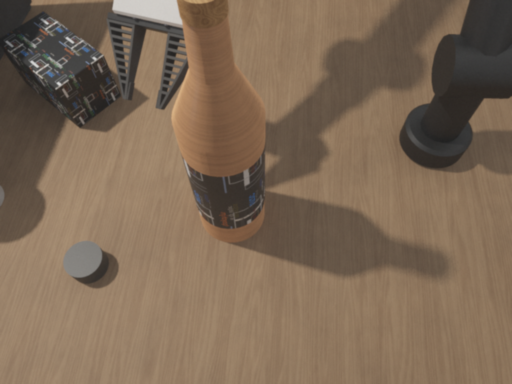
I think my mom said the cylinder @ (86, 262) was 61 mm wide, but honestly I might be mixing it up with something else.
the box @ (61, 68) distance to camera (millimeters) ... 518
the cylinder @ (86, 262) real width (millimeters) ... 47
